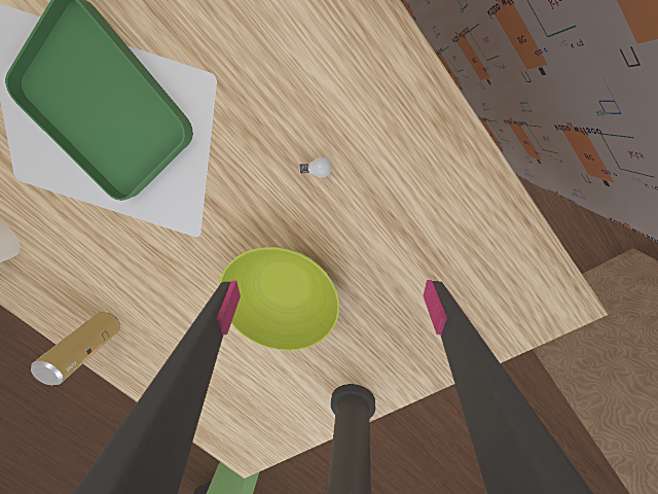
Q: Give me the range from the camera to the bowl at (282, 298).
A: 52.4 centimeters.
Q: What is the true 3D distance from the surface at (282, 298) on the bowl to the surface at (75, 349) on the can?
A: 36 centimeters.
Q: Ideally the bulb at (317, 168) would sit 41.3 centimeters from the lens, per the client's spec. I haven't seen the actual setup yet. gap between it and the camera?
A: 39.9 centimeters.
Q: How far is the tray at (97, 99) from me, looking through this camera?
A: 41.8 centimeters.
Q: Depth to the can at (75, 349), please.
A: 51.1 centimeters.
